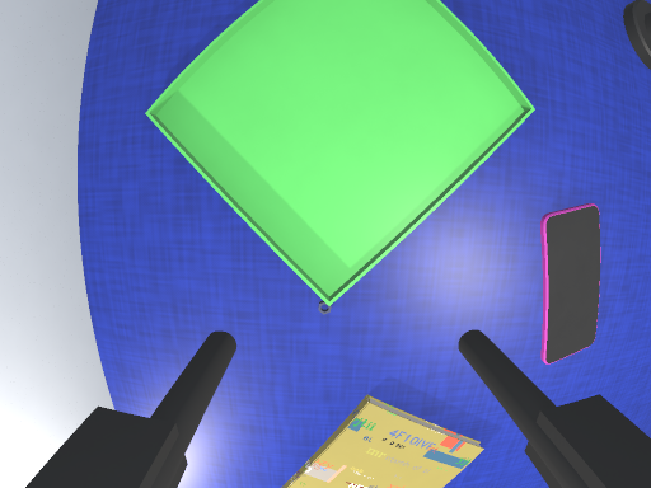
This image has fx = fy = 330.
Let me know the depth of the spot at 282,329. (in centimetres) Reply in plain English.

About 27 centimeters.

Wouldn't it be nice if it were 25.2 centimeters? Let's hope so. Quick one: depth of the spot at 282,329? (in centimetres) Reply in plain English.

About 27 centimeters from the camera.

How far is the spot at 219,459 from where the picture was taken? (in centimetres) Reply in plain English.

Roughly 30.1 centimeters from the viewpoint.

